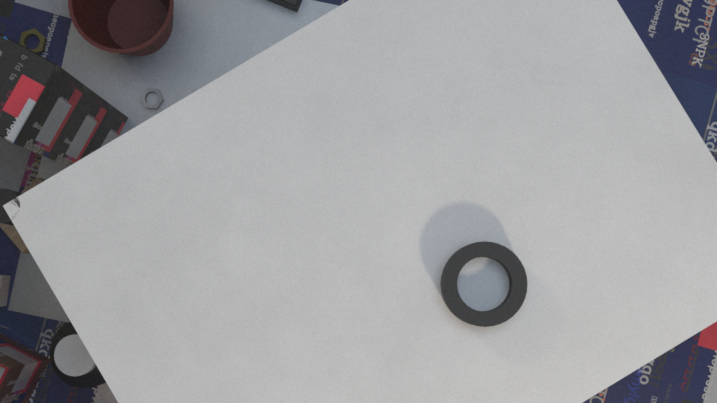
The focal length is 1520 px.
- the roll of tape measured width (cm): 5
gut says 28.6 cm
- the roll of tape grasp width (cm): 5
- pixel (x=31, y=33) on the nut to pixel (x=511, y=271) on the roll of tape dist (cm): 52.2
